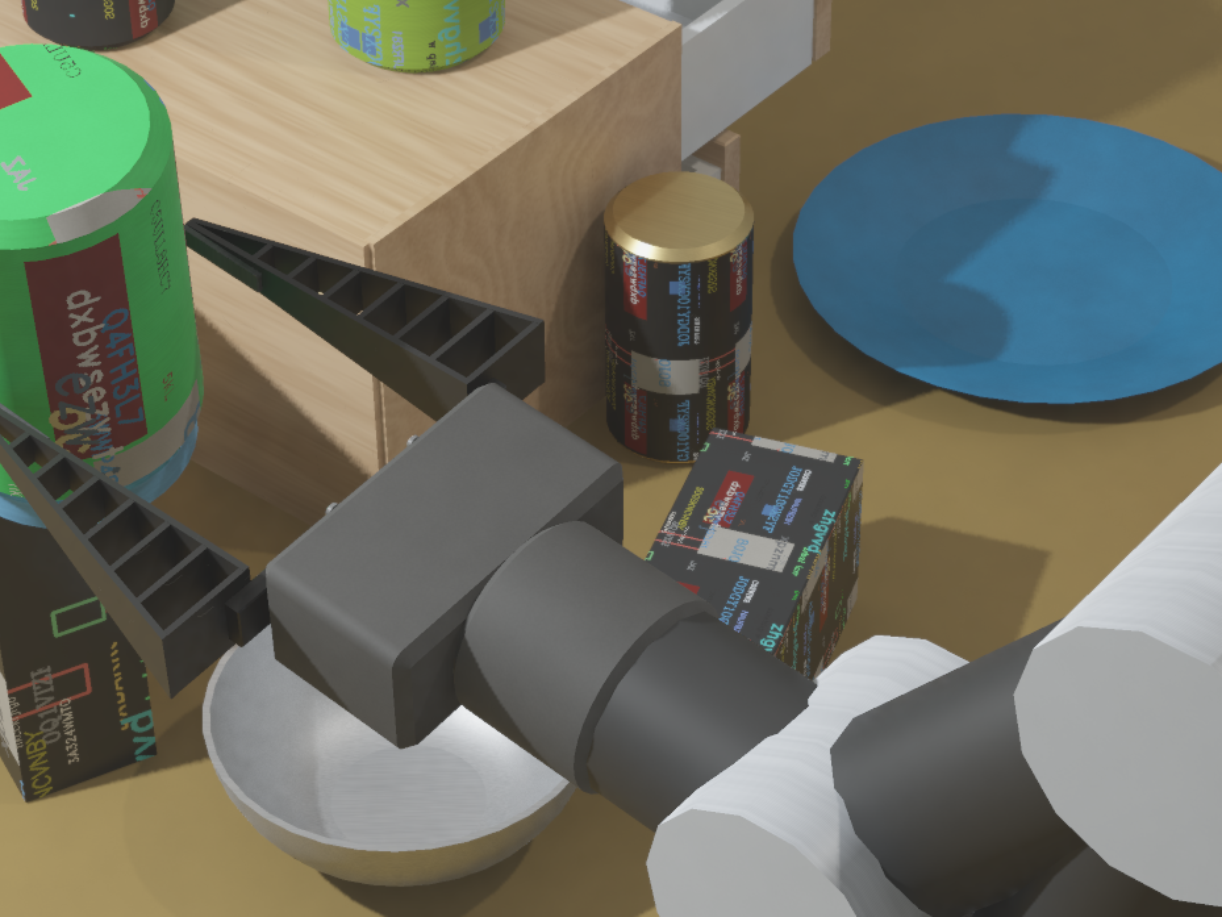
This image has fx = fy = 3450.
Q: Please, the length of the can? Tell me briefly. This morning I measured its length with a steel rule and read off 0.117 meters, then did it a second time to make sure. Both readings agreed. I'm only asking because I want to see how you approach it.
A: The span of the can along its longest direction is 0.117 meters.
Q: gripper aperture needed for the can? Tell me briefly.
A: Width-wise, the can comes in at 0.057 meters.
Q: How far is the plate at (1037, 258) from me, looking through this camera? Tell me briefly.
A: The plate at (1037, 258) sits 1.47 meters from the camera.
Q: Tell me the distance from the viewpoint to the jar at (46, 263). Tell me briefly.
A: Seen from the camera, the jar at (46, 263) lies at a depth of 0.878 meters.
